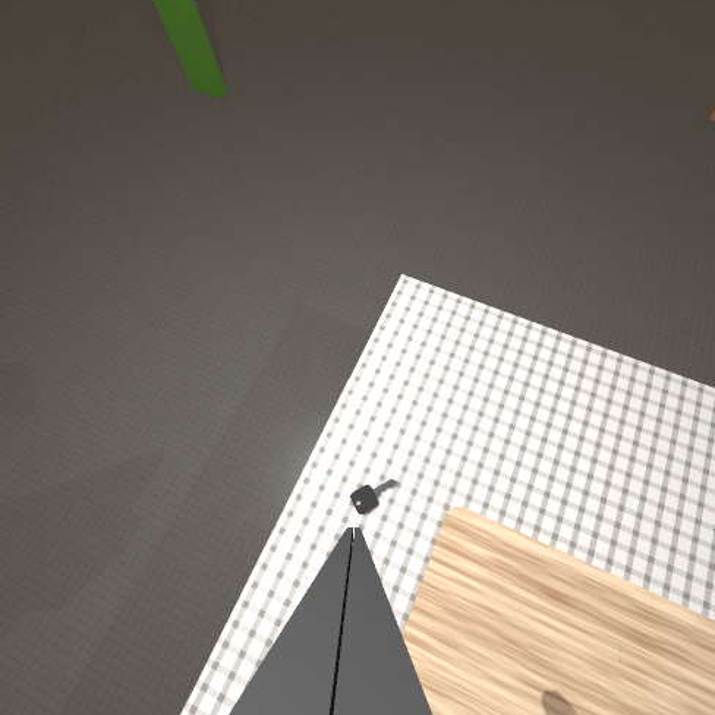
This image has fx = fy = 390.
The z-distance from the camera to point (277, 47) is 159.1 cm.
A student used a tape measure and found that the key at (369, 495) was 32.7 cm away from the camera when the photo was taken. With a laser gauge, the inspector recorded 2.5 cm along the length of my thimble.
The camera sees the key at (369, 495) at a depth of 32.7 cm.
